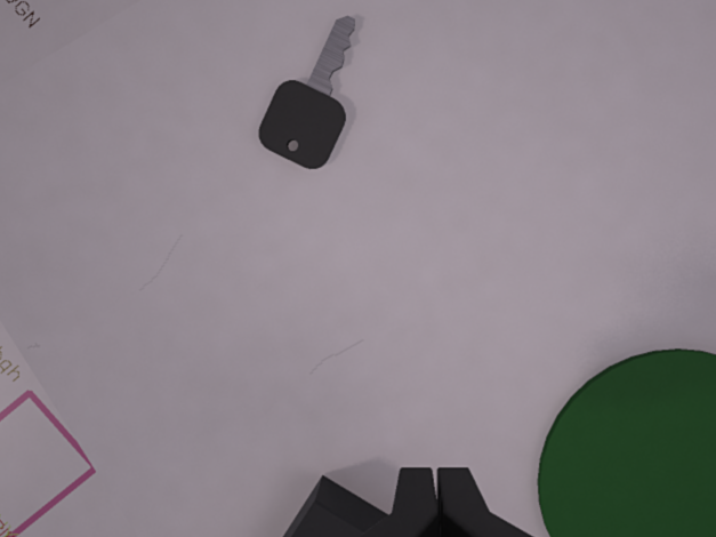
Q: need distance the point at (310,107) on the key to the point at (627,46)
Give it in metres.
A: About 0.114 m
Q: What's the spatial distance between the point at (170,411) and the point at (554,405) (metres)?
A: About 0.143 m
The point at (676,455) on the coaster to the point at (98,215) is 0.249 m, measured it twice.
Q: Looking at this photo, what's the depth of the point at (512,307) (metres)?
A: About 0.225 m
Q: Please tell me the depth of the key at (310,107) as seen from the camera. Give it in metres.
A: About 0.22 m
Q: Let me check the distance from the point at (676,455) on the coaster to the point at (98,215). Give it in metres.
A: 0.249 m
